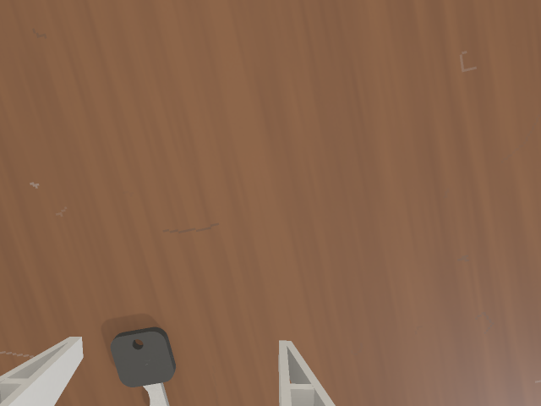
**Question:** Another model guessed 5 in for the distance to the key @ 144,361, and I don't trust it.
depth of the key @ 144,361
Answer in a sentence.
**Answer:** The z-distance from the camera to the key @ 144,361 is 7 in.

